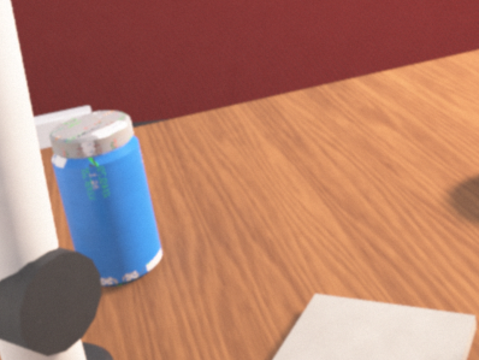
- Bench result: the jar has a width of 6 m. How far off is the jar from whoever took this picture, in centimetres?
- 52.8 cm
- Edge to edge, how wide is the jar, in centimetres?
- 6 m can't be right. It looks like about 6 cm.
